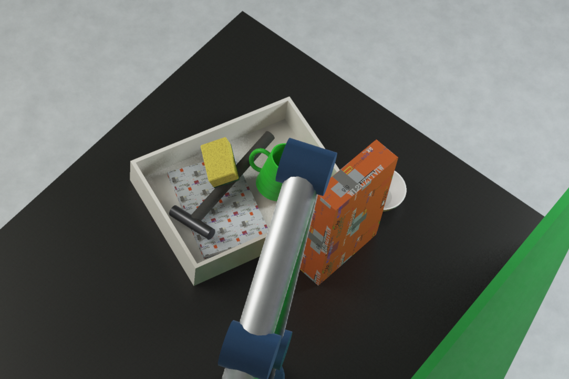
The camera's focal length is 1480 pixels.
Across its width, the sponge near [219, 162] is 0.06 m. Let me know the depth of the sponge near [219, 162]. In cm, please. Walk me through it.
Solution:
Physical size ≈ 6.0 cm (given)
Endpoints: (205, 166), (234, 159)
Size in pixels = √((234 - 205)² + (166 - 159)²) = 30 px
Depth = focal length · physical size / size in pixels = 1480 · 6.0 / 30 = 296.0 cm
